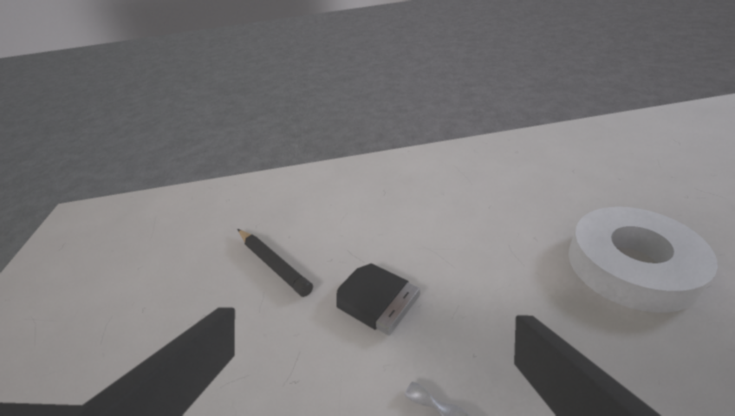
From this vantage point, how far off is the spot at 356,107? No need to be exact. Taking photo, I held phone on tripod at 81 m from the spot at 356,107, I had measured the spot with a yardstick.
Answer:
81 m can't be right. It looks like about 81 in.
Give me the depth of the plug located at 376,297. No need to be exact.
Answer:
approx. 9 in
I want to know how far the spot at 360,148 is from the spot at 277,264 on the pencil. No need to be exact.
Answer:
approx. 58 in
